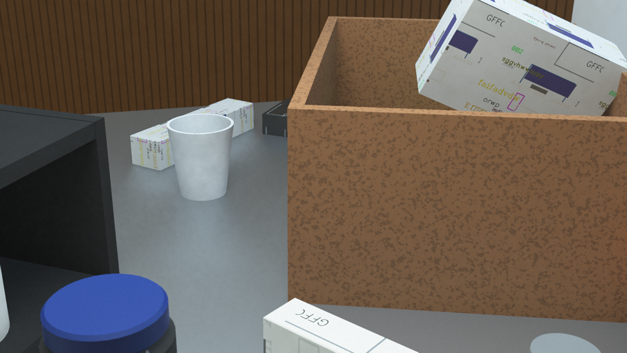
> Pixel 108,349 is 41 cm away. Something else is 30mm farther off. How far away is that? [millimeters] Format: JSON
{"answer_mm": 440}
